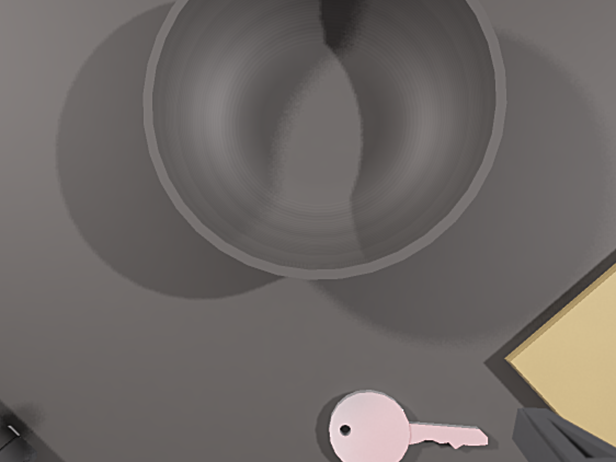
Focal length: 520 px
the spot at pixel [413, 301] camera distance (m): 0.186
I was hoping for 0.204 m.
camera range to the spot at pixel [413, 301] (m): 0.186
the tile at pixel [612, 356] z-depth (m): 0.177
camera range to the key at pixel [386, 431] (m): 0.18
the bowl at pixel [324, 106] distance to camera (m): 0.188
